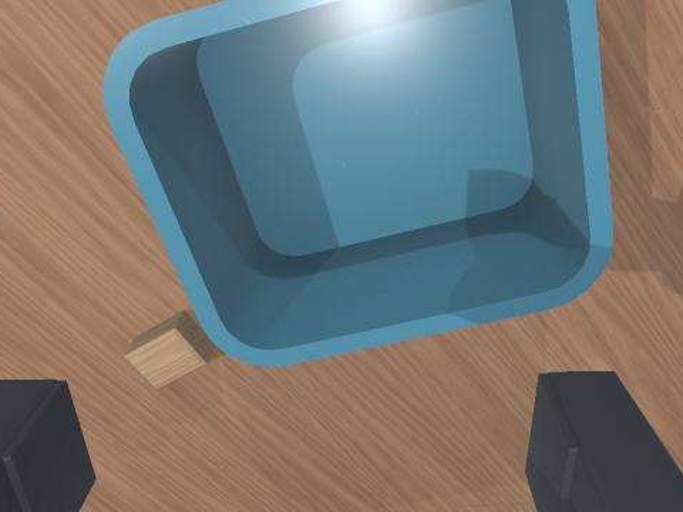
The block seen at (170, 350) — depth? 27 centimetres
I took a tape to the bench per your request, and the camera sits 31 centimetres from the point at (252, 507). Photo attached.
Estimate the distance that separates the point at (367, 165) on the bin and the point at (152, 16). 8.9 centimetres
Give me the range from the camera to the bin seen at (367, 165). 22.3 centimetres
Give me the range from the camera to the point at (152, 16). 20.6 centimetres
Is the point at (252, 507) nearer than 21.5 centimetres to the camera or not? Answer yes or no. no
